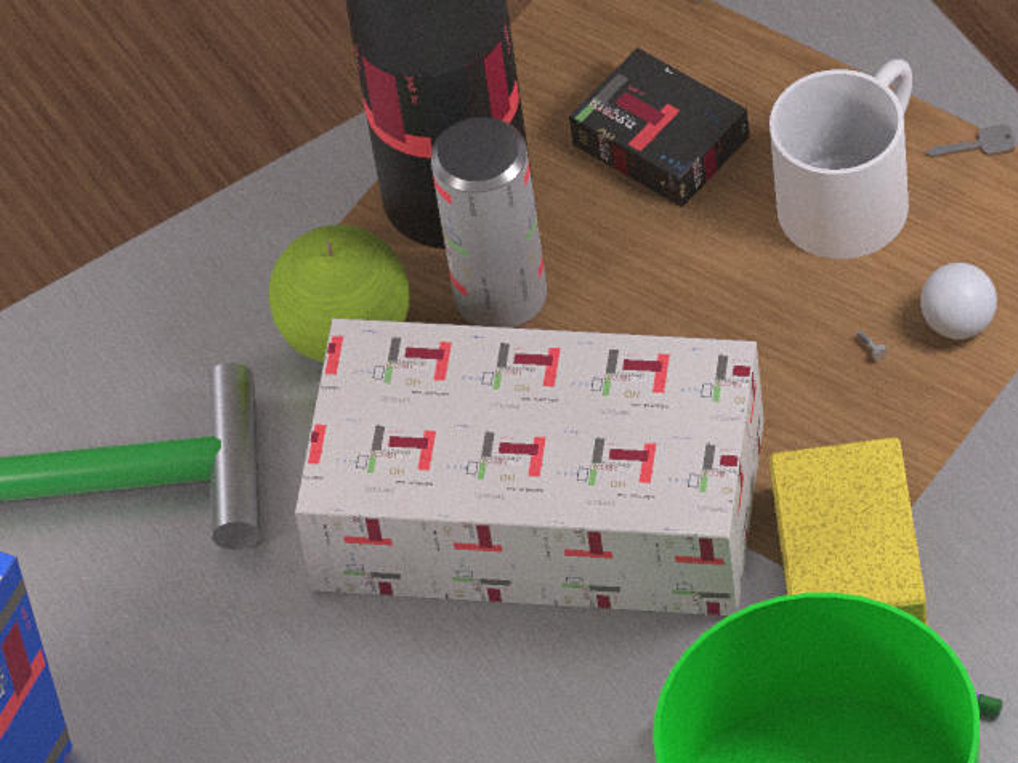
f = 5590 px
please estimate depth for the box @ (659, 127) Somewhere near 3.21 m.
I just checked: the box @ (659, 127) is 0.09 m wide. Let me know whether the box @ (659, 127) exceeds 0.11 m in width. no
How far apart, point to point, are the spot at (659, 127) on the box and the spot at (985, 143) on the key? It comes to 0.2 m.
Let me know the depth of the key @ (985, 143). The depth is 3.37 m.
